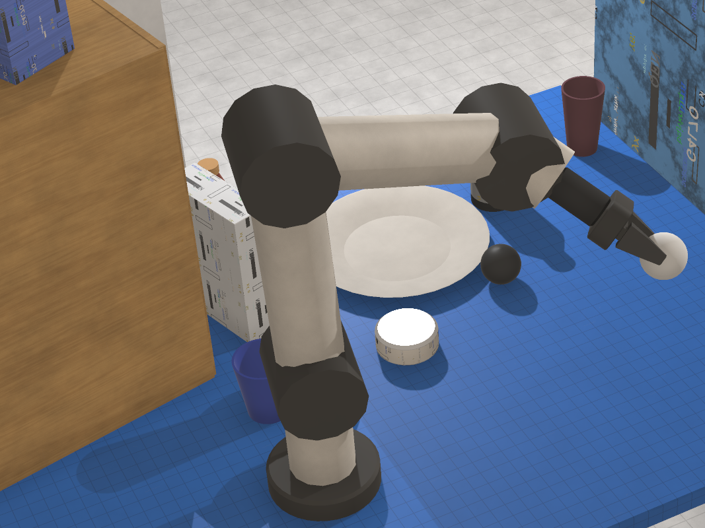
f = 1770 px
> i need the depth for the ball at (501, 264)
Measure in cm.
245 centimetres.
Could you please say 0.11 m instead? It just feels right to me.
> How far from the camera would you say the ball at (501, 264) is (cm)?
245 centimetres.
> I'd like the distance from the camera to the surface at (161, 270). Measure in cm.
222 centimetres.
